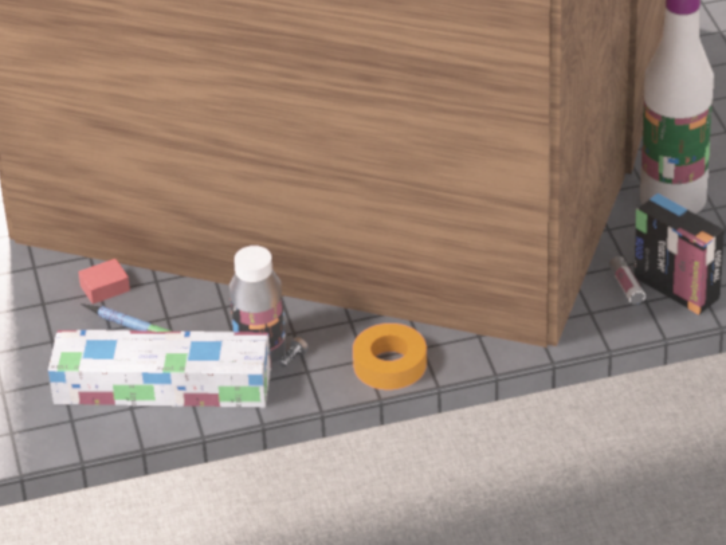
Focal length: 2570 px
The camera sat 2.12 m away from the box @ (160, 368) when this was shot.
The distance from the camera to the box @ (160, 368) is 2.12 m.
